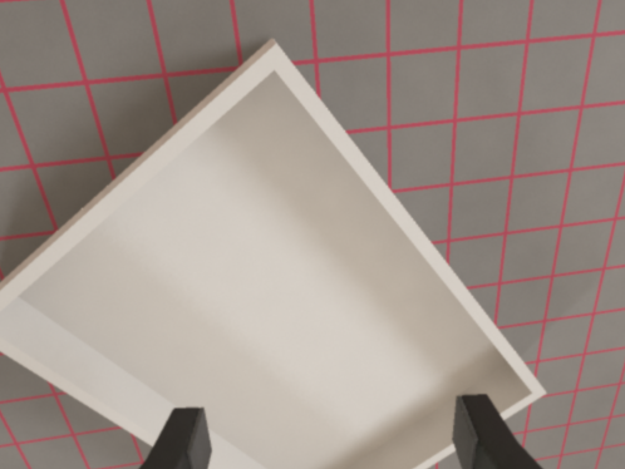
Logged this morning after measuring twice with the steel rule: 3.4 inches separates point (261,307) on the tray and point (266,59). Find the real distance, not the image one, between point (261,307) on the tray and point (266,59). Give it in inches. 3.4 inches
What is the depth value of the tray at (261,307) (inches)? About 6.8 inches
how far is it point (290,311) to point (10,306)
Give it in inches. About 3.5 inches
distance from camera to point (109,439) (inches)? About 7.6 inches
